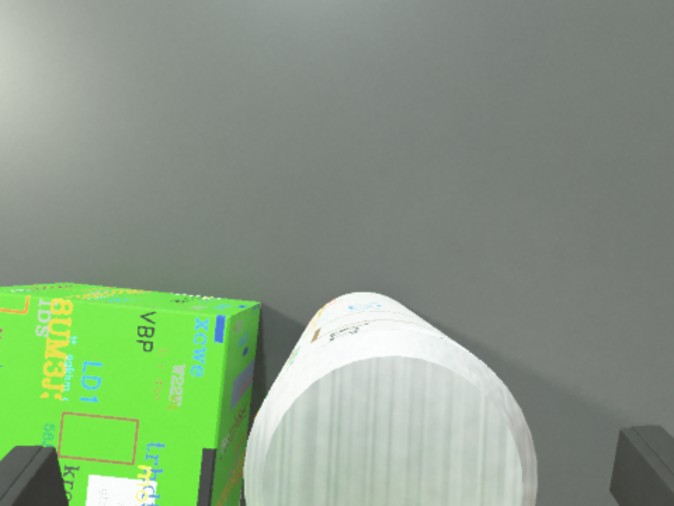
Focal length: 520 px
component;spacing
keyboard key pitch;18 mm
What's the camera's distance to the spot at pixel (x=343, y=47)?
Relative to the camera, the spot at pixel (x=343, y=47) sits at a depth of 227 mm.
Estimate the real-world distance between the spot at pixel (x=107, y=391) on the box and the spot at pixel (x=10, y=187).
The vector from the spot at pixel (x=107, y=391) on the box to the spot at pixel (x=10, y=187) has a length of 119 mm.
